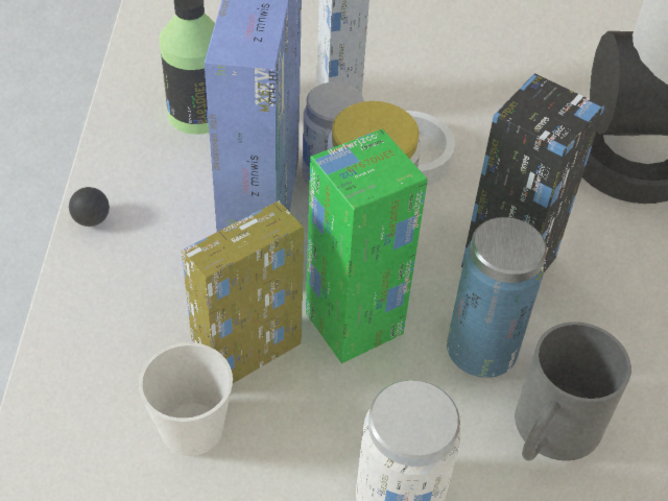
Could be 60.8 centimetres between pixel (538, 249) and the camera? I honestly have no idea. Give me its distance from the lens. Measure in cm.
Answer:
82.9
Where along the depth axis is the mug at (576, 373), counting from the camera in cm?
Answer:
90.4
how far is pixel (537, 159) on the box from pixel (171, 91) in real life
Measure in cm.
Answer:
42.1
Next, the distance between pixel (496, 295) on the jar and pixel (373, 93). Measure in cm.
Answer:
41.6
